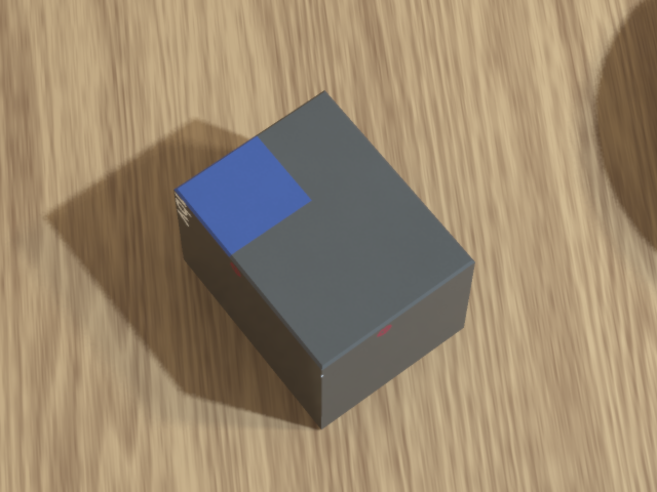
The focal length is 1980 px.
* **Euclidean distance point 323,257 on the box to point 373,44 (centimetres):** 11
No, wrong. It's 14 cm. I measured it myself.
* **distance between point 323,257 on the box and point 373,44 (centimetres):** 14
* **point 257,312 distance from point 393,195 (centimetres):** 6
